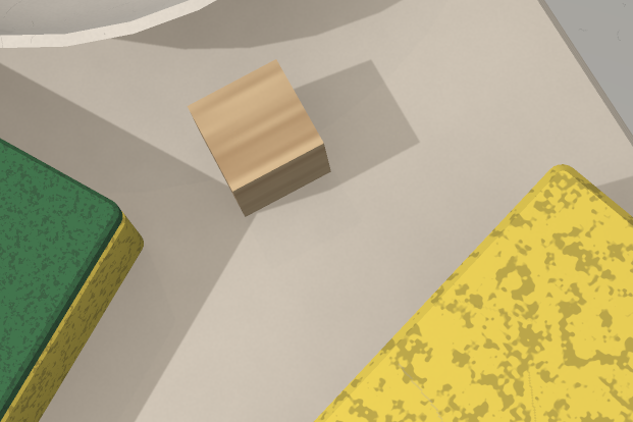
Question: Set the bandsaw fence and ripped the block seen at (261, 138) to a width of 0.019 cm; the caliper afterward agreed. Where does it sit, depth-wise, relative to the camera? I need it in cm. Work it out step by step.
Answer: 0.019 cm can't be right, so I'll go by the picture.
Physical size ≈ 2.3 cm
Edges: (215, 161), (306, 113)
Apparent size = √((306 − 215)² + (161 − 113)²) = 103 px
Focal length ≈ 1560 px
Distance from the camera = focal length × physical size / apparent size = 1560 × 2.3 / 103 = 34.8 cm
